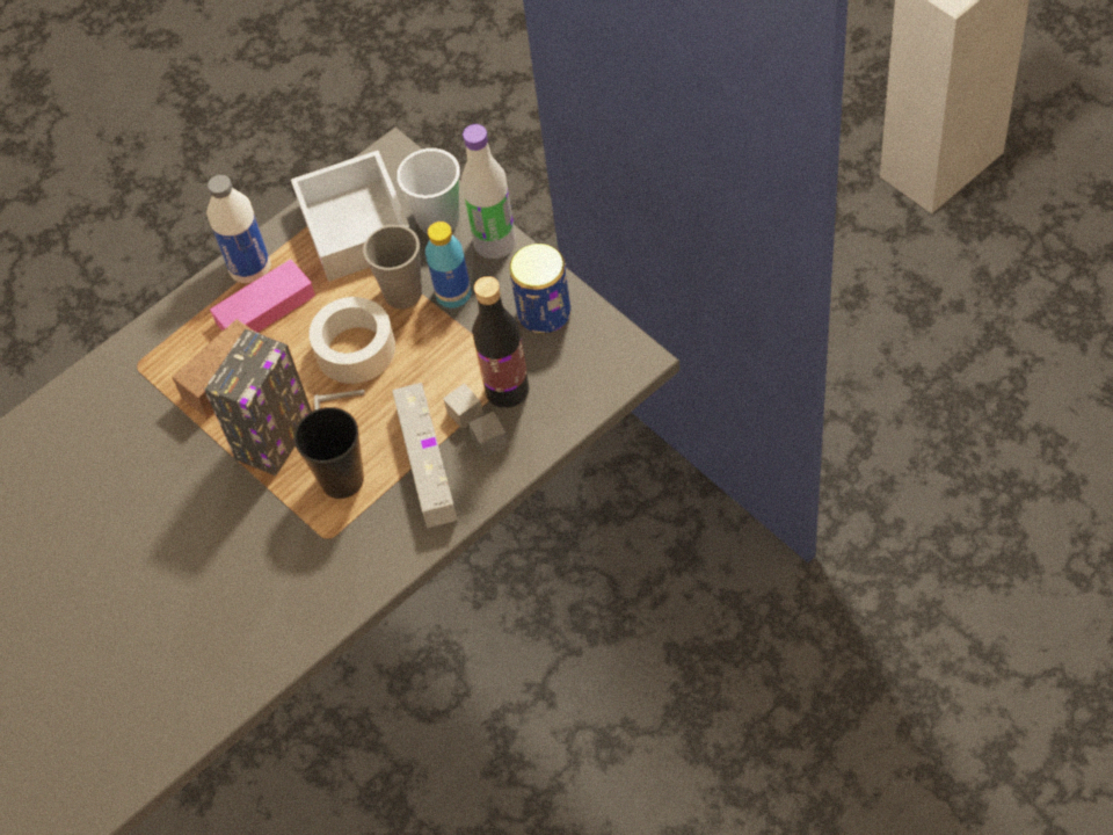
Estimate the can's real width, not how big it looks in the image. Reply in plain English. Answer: 0.07 m, roughly.
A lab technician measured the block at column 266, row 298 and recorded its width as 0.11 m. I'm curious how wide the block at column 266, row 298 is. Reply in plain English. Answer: That's given as 0.11 m.
